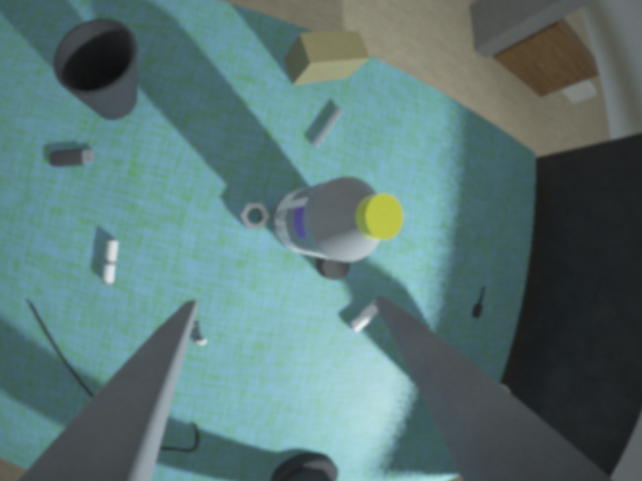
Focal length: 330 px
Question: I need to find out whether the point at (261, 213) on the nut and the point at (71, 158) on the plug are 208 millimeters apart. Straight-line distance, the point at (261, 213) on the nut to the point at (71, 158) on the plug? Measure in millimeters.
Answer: 206

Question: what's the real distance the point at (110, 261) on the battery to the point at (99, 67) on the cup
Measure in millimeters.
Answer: 195

